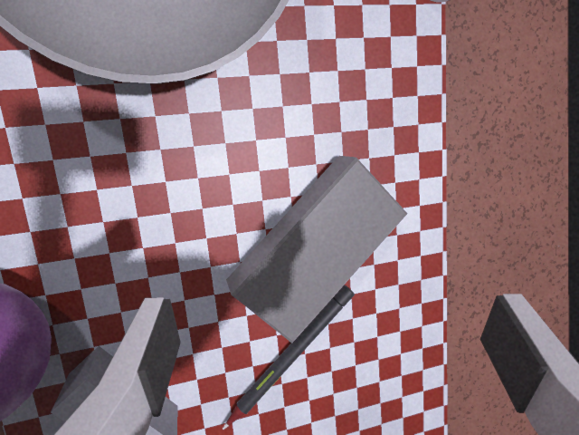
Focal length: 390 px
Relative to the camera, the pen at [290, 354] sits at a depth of 247mm.
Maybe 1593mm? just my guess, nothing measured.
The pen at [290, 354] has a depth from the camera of 247mm.
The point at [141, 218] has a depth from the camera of 217mm.
